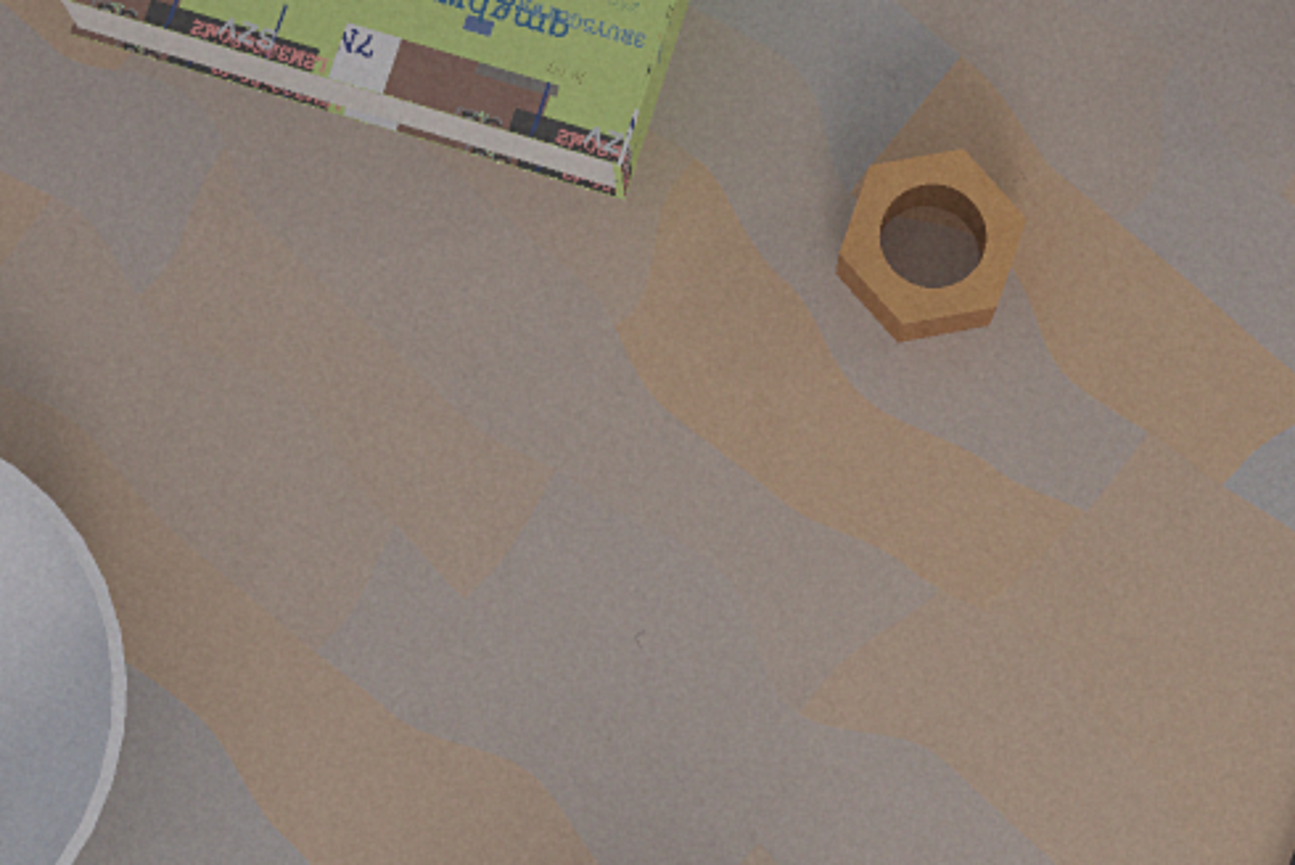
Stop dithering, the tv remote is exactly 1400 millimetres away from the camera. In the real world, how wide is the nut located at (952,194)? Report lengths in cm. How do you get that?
Distance: about 70.5 cm
Edge pixels: (851, 219), (1008, 272)
Size in pixels = sqrt((1008 - 851)^2 + (272 - 219)^2) = 166 px
Focal length: about 3050 px
Actual size = distance * size in pixels / focal length = 70.5 * 166 / 3050 = 3.8 cm
